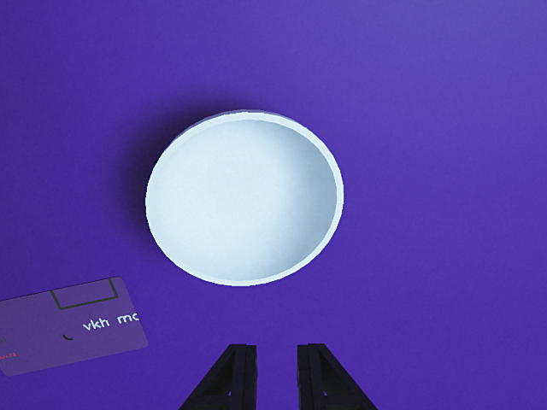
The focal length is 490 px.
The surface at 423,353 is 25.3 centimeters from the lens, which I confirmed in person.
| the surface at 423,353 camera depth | 25.3 centimeters |
